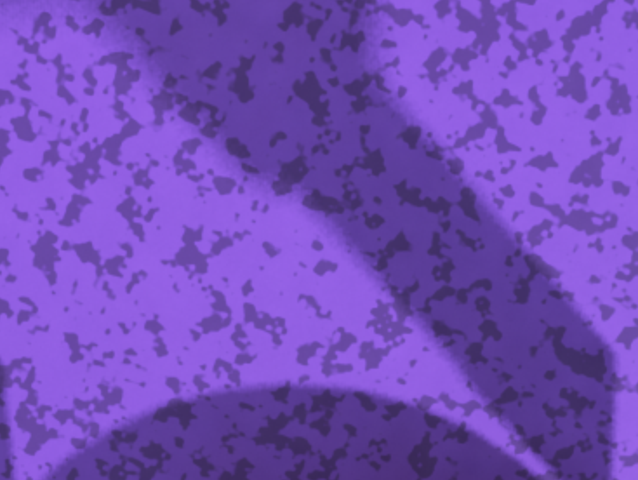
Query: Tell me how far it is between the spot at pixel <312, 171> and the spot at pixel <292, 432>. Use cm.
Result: around 4 cm
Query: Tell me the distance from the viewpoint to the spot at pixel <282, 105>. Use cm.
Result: around 12 cm
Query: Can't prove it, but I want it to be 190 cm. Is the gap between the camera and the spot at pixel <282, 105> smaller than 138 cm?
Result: yes
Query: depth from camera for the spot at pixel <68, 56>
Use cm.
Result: around 12 cm
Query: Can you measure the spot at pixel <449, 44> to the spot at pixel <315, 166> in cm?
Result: around 2 cm
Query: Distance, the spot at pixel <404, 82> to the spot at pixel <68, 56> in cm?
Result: around 4 cm
